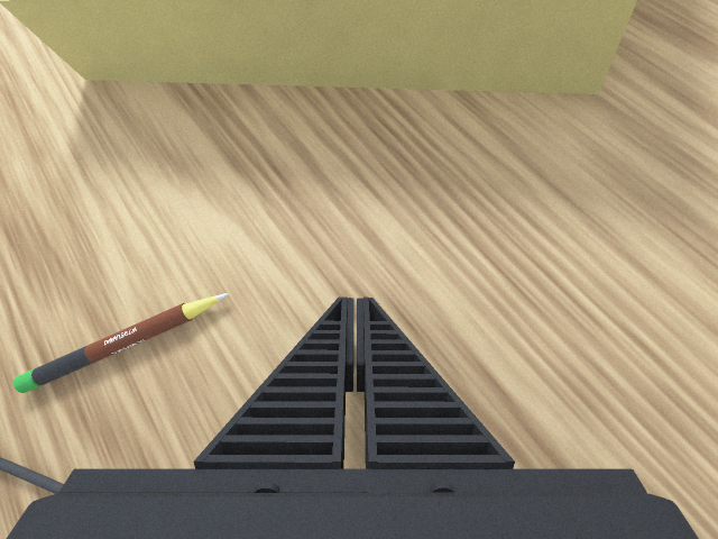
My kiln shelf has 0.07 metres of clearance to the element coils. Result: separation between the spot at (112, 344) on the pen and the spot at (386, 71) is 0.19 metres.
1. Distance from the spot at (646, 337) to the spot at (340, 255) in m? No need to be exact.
0.13
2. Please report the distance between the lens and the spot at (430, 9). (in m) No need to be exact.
0.18
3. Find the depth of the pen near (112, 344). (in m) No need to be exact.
0.21
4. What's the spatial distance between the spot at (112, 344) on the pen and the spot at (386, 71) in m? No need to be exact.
0.19
